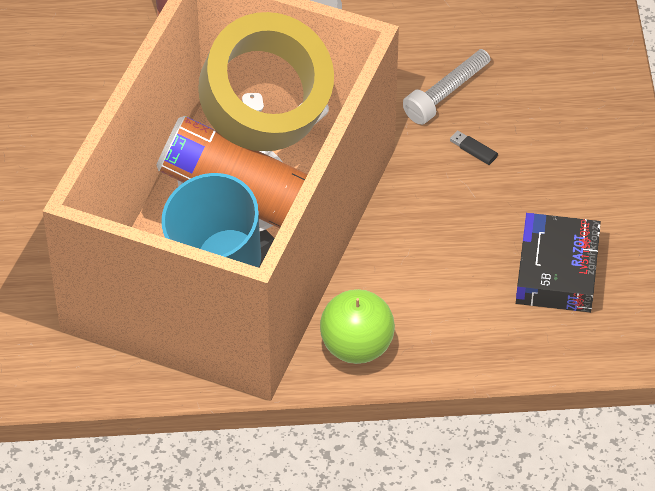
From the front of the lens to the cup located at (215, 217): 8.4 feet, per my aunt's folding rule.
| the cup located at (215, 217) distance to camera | 8.4 feet |
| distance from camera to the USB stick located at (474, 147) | 9 feet |
